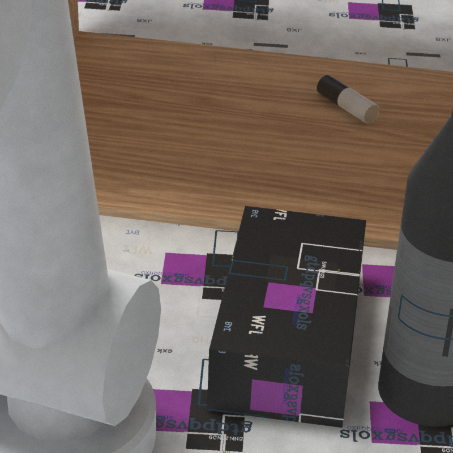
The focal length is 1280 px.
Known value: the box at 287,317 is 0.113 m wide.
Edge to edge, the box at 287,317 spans 0.113 m.
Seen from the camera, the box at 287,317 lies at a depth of 1.065 m.
